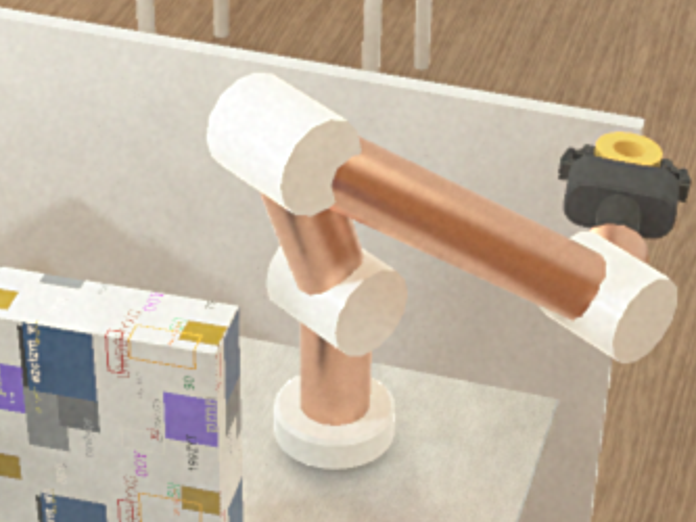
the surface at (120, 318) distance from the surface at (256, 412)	0.4 metres.
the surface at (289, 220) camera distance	1.6 metres.
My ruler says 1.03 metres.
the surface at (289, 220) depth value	1.03 metres.
